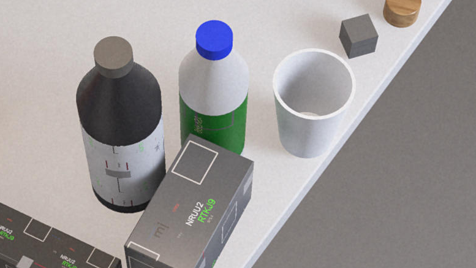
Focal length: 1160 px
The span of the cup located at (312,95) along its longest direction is 10 cm.
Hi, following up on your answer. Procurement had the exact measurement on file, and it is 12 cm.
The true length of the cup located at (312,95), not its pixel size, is 12 cm.
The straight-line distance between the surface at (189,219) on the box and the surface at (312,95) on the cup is 23.1 cm.
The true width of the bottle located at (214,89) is 6.9 cm.
